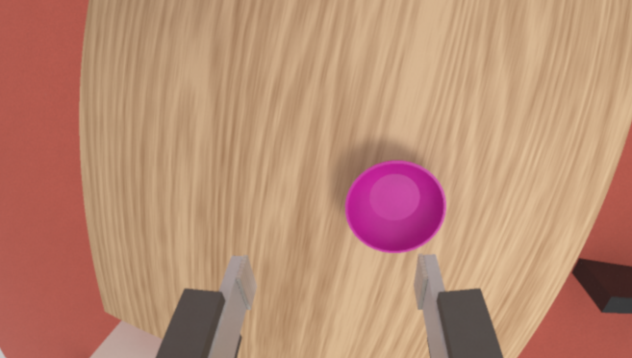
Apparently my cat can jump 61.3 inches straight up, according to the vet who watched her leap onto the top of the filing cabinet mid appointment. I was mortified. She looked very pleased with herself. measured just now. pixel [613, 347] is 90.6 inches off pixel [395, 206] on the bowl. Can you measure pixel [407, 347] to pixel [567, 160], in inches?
Straight line: 14.8 inches.
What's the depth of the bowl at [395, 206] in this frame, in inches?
16.3 inches from the camera.
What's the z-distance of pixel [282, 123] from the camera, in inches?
That's 16.1 inches.
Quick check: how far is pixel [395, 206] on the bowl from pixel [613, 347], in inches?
That's given as 90.6 inches.
